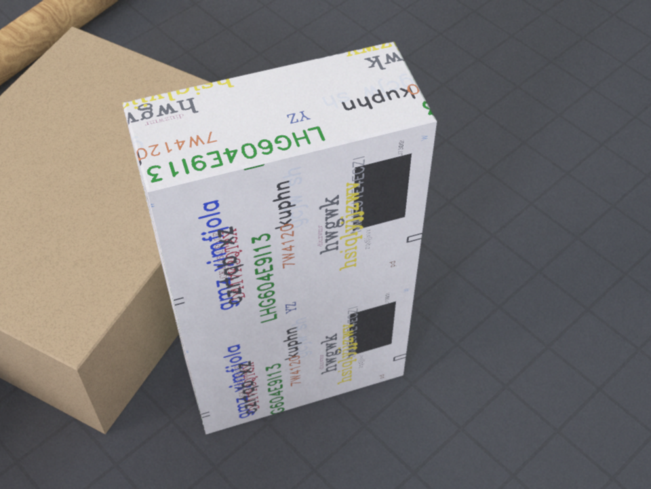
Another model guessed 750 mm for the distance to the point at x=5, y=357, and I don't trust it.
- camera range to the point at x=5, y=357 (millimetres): 427
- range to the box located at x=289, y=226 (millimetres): 334
